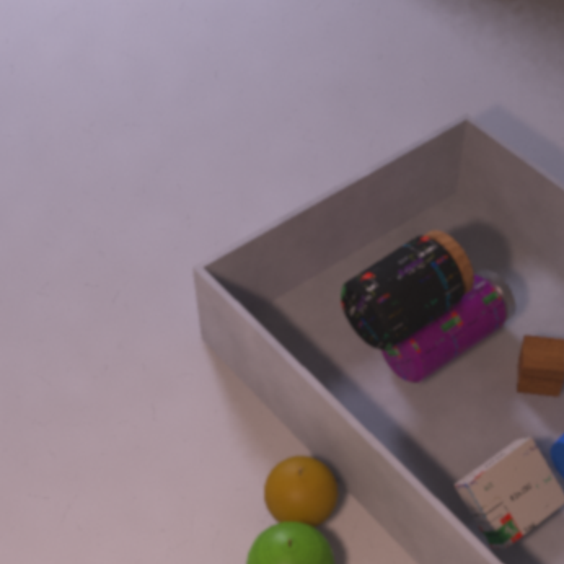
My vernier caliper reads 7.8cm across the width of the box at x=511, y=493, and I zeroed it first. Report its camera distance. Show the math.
Real span ≈ 7.8 cm (from the question)
Edge pixels: (475, 519), (548, 467)
Span in pixels = sqrt((548 - 475)^2 + (519 - 467)^2) = 90 px
Focal length ≈ 1110 px
Distance from the camera = focal length * real span / span in pixels = 1110 * 7.8 / 90 = 96.2 cm
